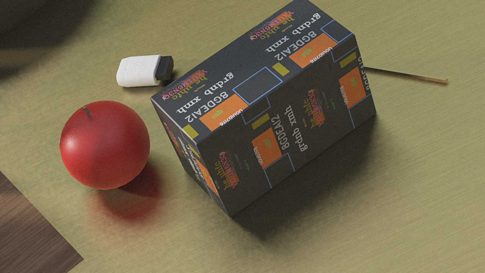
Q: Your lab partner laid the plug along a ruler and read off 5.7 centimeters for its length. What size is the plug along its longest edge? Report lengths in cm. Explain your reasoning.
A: Actual span ~ 5.7 cm (as stated)
There's nothing to calculate: the length is 5.7 cm.
